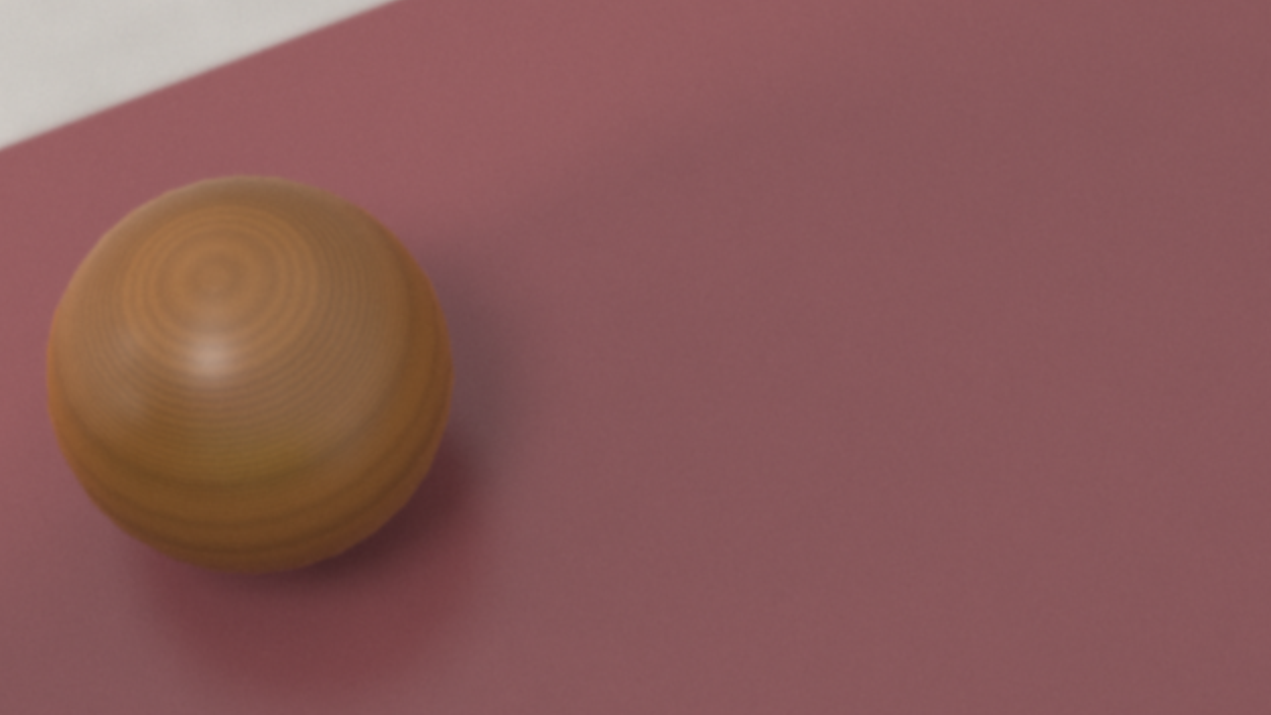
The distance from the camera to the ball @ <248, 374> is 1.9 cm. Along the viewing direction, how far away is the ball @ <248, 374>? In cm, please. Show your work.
1.9 cm can't be right, so I'll go by the picture.
True size: about 4.1 cm
Edges: (69, 284), (429, 464)
Apparent size = sqrt((429 - 69)^2 + (464 - 284)^2) = 402 px
Focal length: about 2560 px
Depth = focal length * true size / apparent size = 2560 * 4.1 / 402 = 26.1 cm
